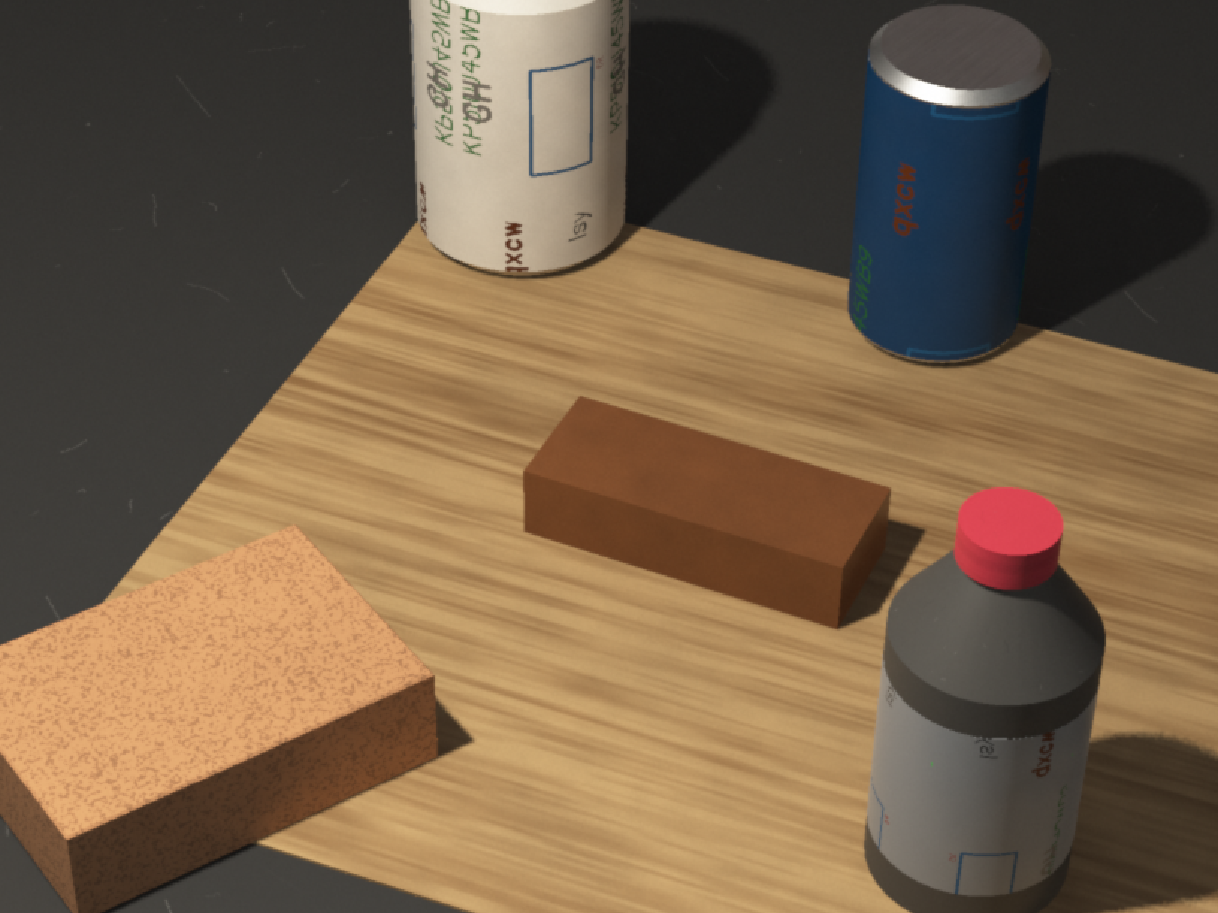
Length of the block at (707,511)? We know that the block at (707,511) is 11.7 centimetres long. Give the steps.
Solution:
True size ≈ 11.7 cm (your figure)
There's nothing to calculate: the length is 11.7 cm.
